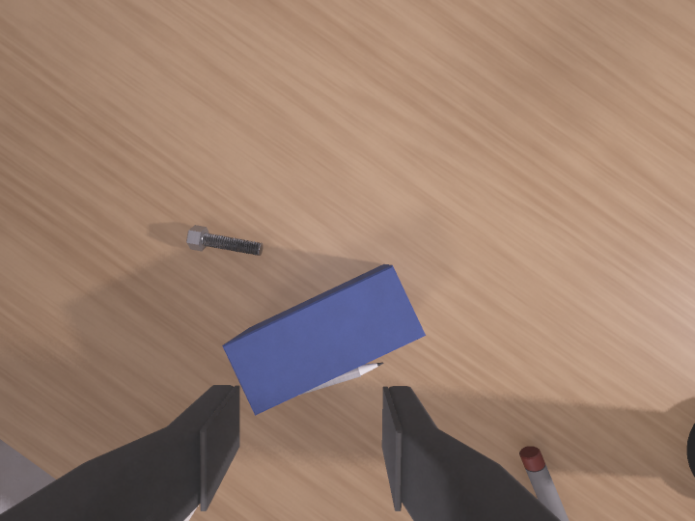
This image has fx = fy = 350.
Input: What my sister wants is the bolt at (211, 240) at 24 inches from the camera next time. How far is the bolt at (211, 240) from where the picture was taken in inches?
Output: about 11.9 inches
